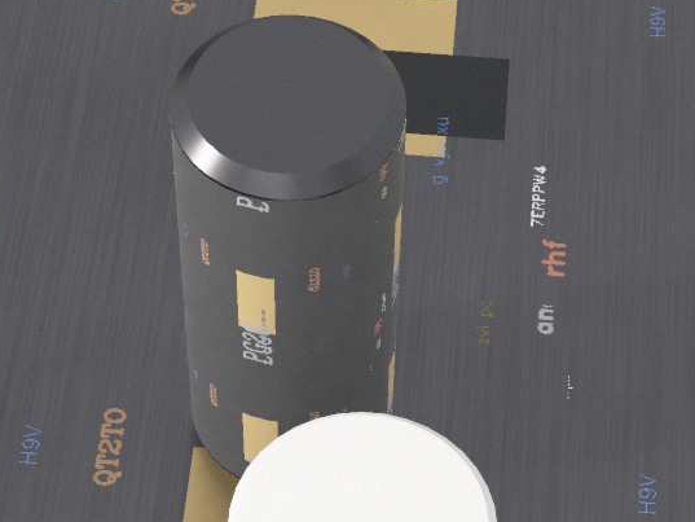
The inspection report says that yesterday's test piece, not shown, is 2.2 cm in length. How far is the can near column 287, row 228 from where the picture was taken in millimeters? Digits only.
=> 567
